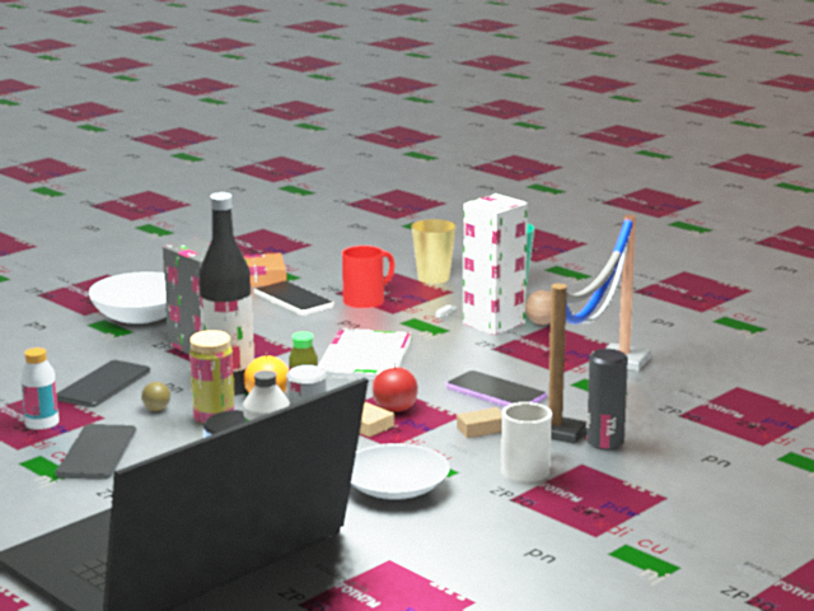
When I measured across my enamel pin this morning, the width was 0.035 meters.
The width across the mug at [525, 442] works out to 0.06 meters.
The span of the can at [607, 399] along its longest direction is 0.14 meters.
